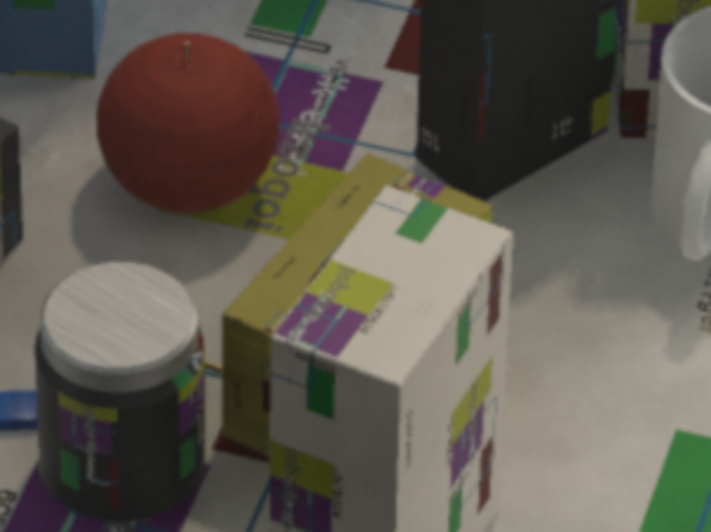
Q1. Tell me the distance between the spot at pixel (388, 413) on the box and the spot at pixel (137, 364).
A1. 14 centimeters

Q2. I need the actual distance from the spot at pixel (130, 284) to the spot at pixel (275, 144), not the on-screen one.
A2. 17 centimeters

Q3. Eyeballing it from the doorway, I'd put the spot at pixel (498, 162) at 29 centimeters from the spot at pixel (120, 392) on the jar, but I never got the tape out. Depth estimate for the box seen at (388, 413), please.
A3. 201 centimeters

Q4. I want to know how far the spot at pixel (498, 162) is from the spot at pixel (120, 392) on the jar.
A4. 27 centimeters

